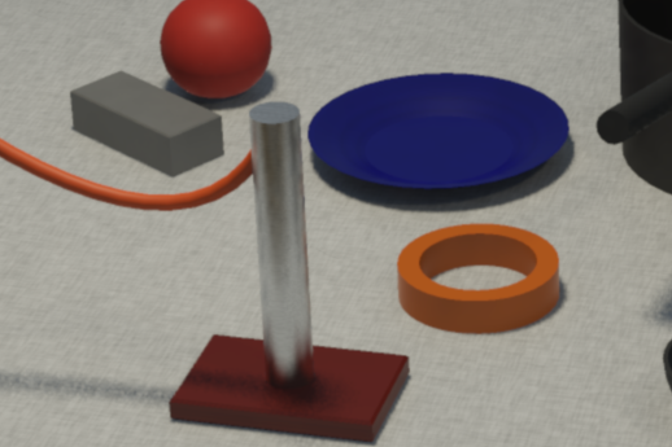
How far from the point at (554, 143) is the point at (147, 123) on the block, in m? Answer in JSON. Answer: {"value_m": 0.3}
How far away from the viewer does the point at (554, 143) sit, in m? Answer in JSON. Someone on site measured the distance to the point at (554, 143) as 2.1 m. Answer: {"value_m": 2.1}
